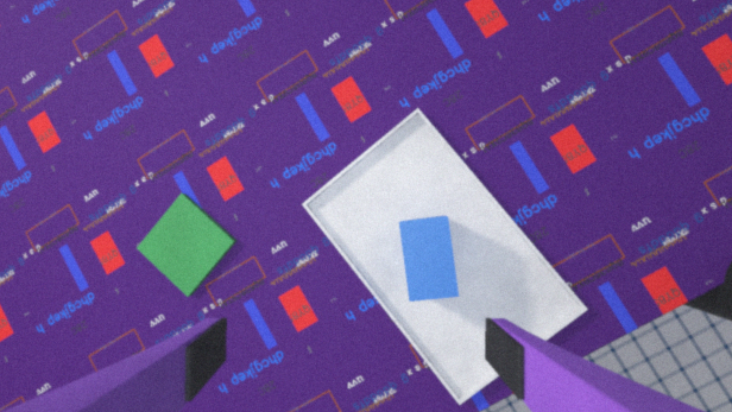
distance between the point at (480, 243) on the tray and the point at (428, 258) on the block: 0.09 metres.
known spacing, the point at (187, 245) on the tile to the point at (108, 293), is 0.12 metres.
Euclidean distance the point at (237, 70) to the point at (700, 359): 1.18 metres.
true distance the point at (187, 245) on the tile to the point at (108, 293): 0.12 metres.
